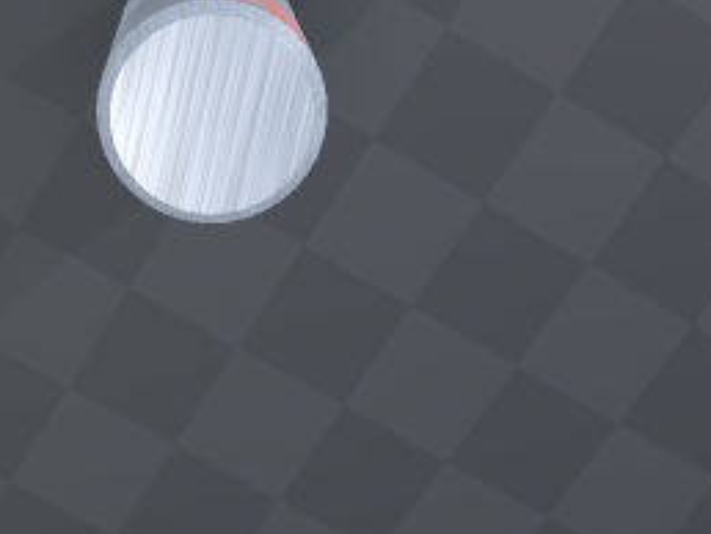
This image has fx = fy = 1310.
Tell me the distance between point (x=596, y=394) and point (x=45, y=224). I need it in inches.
9.1 inches.
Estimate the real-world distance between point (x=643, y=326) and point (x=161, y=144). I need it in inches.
9.7 inches.
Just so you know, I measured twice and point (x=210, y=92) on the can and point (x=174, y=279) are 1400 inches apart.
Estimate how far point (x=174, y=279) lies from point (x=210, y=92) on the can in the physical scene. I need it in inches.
About 6.3 inches, going by the photo. Is 1400 inches a typo?
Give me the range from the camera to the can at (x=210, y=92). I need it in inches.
14.3 inches.
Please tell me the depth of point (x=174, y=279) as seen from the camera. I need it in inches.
20.1 inches.
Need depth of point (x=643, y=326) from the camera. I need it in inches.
21.3 inches.
